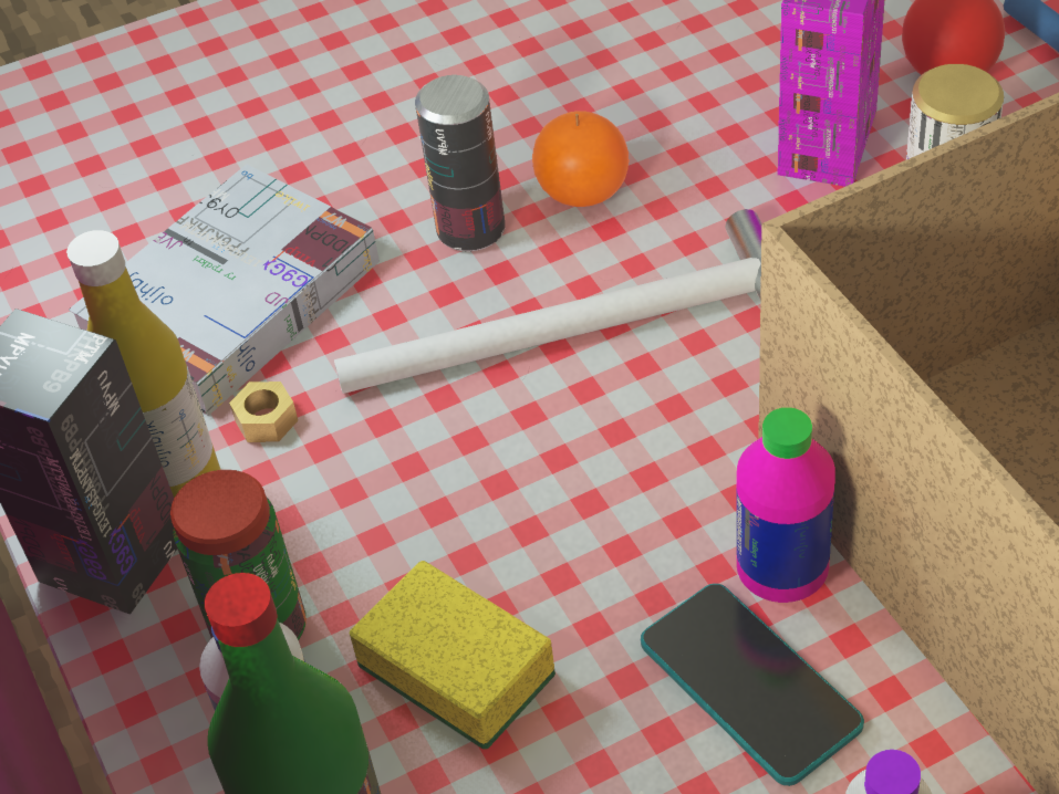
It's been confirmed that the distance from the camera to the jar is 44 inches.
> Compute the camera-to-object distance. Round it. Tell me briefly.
According to the information above, 44 inches.
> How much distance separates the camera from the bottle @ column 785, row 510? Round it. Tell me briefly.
That's 46 inches.
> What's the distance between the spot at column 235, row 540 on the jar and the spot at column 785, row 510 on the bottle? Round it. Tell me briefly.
I get 13 inches.
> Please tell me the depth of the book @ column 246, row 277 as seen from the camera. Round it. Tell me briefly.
55 inches.
